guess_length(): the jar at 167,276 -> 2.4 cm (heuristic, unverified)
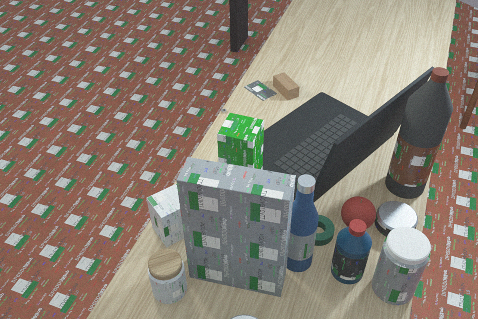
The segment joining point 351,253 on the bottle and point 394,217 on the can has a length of 19.4 cm.
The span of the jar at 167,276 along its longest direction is 10.5 cm.
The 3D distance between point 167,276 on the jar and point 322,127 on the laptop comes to 60.7 cm.
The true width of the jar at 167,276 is 6.3 cm.
